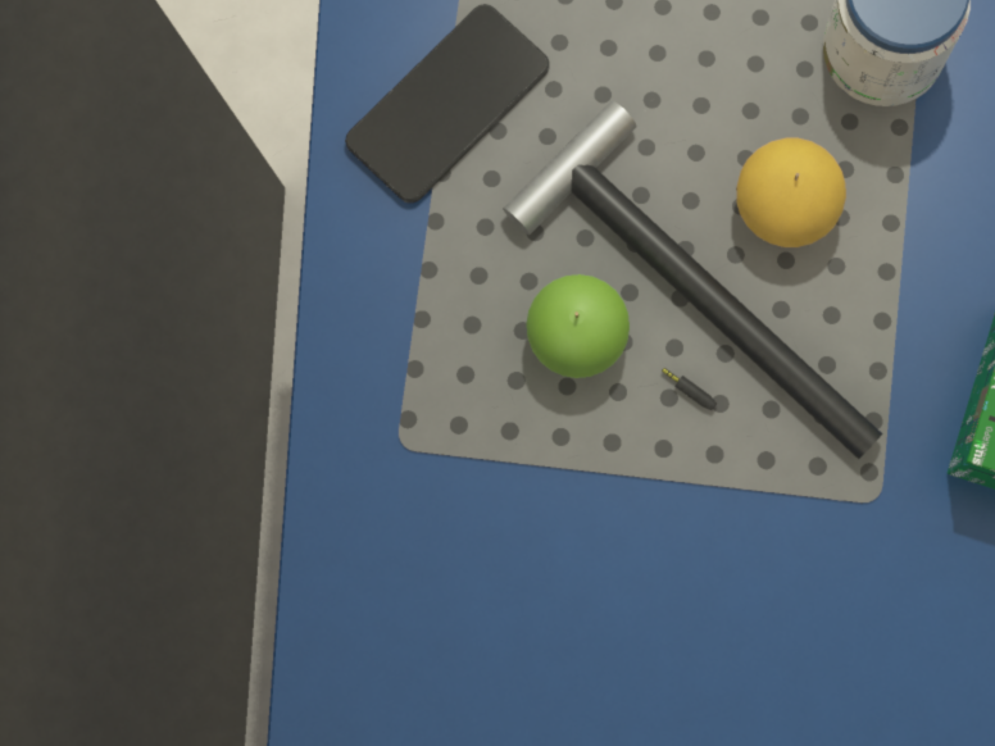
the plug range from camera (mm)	1204
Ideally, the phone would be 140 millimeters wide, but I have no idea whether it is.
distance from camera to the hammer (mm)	1205
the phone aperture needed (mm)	72
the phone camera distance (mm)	1246
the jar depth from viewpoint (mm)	1143
